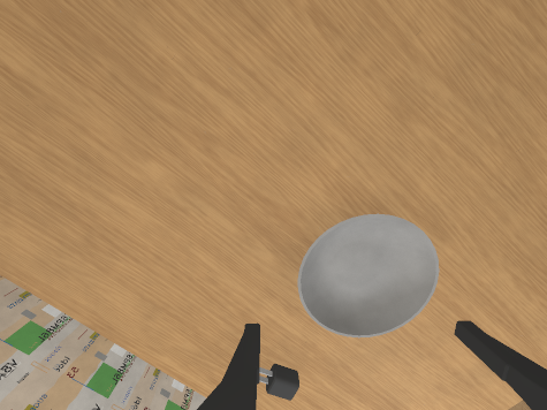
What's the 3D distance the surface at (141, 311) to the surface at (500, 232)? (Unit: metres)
0.413 m
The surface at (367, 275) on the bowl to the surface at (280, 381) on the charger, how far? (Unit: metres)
0.164 m
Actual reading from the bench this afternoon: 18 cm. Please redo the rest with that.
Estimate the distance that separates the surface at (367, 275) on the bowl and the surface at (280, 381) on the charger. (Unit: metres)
0.18 m
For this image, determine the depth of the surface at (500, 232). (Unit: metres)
0.29 m
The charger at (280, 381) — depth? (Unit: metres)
0.307 m
